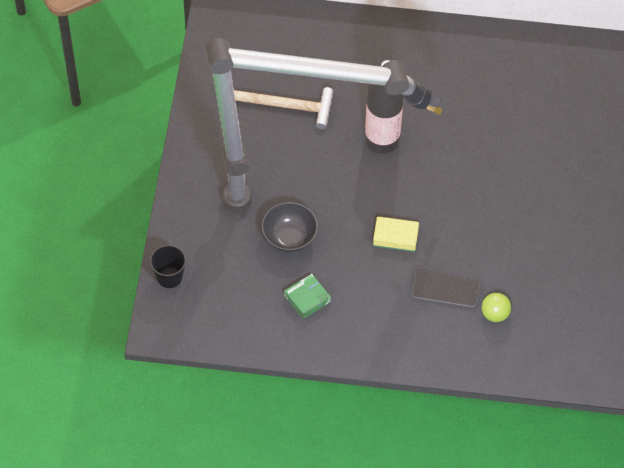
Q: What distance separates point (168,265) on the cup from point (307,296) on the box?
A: Approximately 1 foot.
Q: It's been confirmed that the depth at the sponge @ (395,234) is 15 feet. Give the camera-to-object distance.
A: 15 feet.
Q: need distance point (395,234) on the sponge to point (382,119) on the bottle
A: Approximately 1 foot.
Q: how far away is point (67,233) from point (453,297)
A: Approximately 4 feet.
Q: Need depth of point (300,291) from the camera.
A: Approximately 15 feet.
